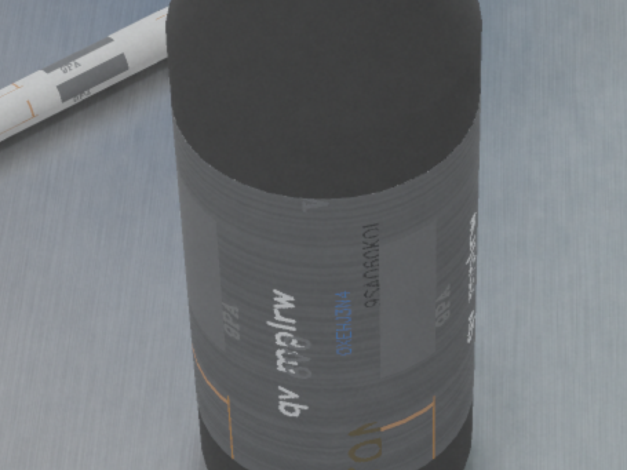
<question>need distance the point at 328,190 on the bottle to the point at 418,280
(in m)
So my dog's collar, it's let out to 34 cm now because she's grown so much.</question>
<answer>0.032 metres</answer>
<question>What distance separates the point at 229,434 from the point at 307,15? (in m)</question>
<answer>0.108 metres</answer>
